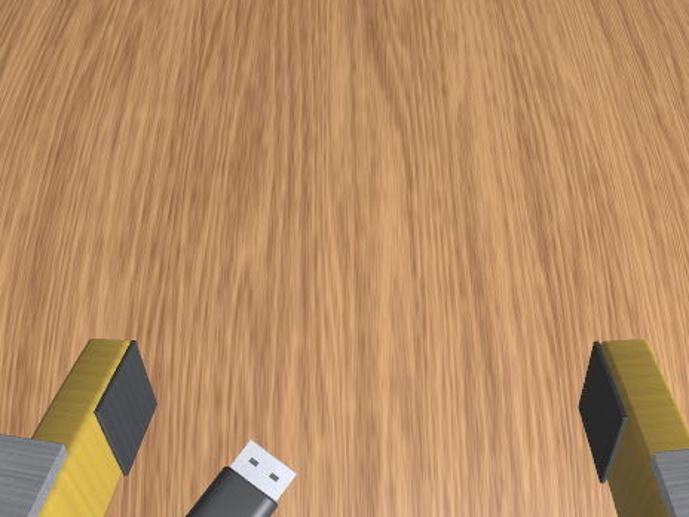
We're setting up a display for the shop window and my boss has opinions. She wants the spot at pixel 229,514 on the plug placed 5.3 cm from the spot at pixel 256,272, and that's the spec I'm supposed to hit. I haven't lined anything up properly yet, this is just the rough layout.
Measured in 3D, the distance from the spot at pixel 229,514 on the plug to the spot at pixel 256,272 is 6.7 cm.
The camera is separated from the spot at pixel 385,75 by 20.8 cm.
